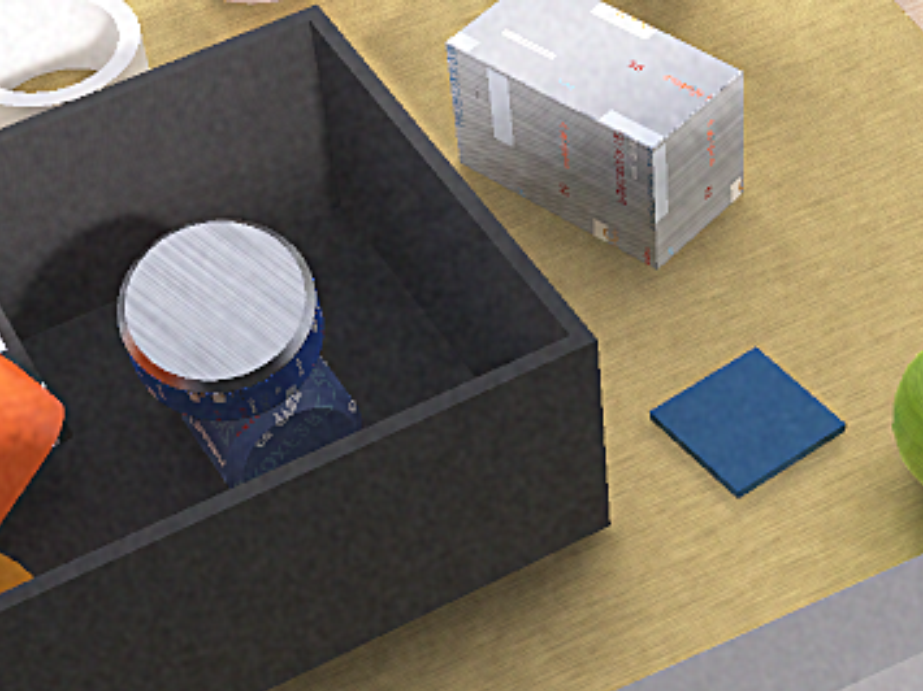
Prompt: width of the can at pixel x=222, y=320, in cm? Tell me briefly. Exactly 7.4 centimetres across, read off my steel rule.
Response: Edge to edge, the can at pixel x=222, y=320 spans 7.4 centimetres.

